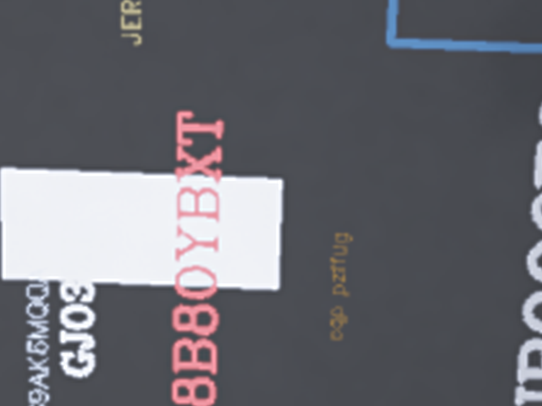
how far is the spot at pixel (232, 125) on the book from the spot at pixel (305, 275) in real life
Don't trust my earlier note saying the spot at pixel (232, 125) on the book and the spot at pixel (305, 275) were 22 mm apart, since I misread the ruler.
31 mm
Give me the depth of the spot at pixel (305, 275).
191 mm
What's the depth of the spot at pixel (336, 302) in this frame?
192 mm
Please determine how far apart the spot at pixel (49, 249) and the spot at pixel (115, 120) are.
27 mm
